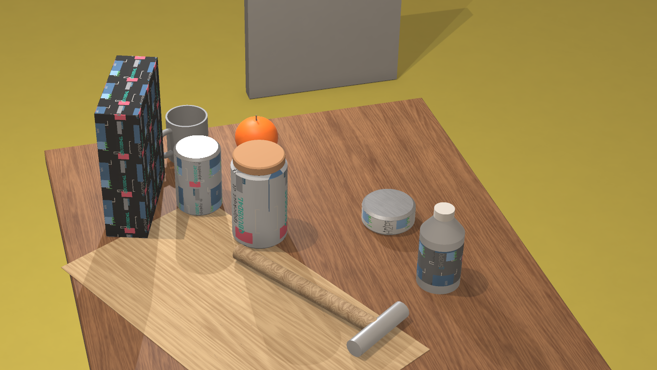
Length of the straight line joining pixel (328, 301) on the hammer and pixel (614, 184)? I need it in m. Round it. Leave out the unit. 1.6
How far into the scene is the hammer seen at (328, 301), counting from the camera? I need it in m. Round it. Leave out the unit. 1.8
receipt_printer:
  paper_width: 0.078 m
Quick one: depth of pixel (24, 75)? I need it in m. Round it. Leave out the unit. 3.6
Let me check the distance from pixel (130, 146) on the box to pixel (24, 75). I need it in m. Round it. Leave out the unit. 1.9
